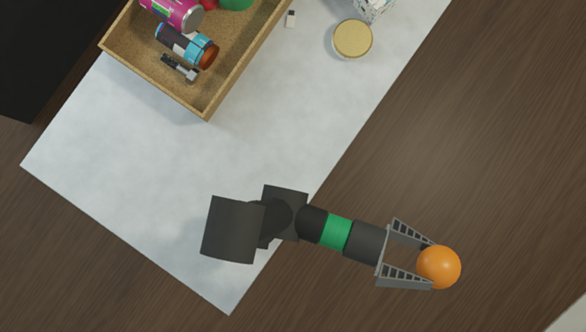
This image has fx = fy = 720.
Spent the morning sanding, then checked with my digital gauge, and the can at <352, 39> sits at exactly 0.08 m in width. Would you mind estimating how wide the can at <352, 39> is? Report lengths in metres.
0.08 m
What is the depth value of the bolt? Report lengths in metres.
1.44 m
